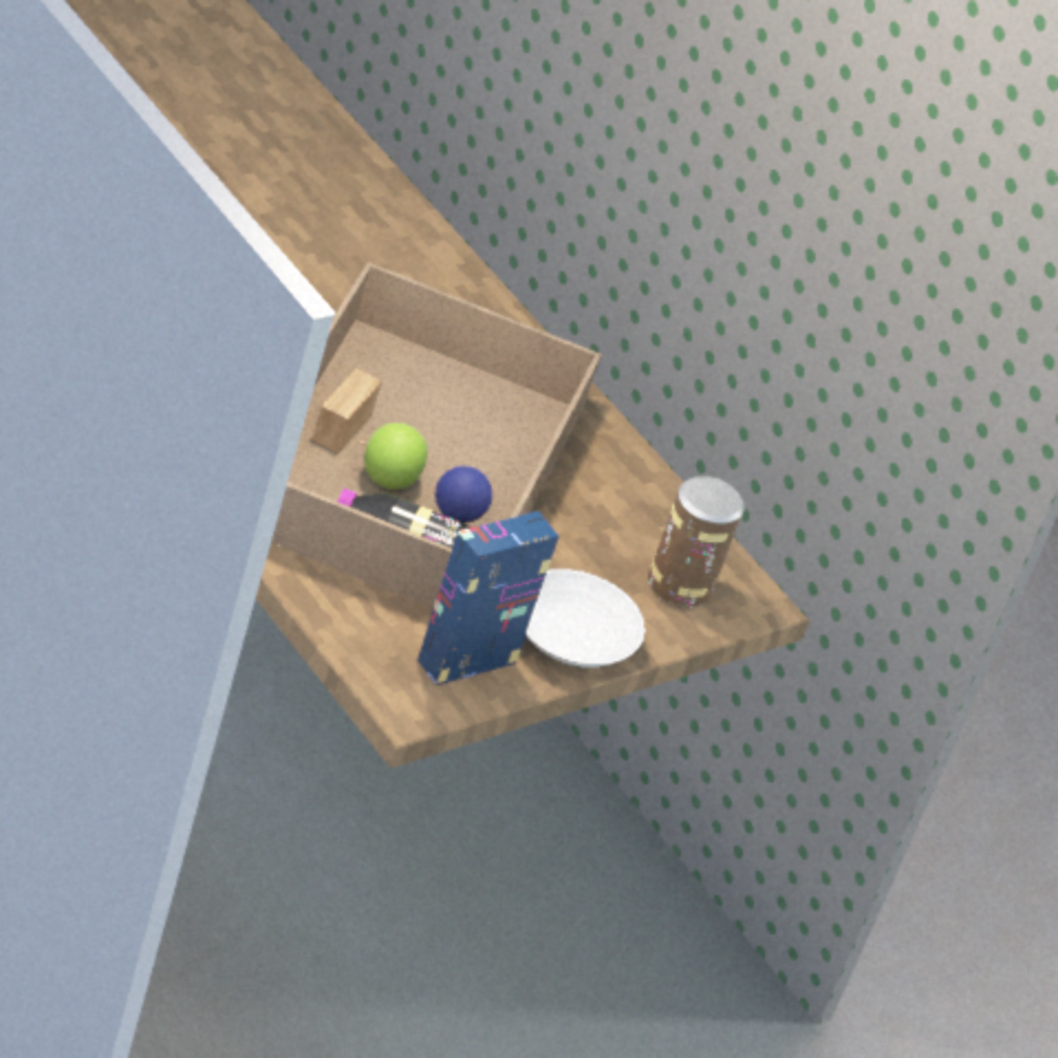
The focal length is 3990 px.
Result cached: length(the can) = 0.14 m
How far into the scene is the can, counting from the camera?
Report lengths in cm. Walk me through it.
True size ≈ 14.0 cm, as given
Opposite edges: (672, 602), (718, 480)
Apparent size = √((718 - 672)² + (602 - 480)²) = 130 px
Depth = focal length · true size / apparent size = 3990 · 14.0 / 130 = 429.7 cm
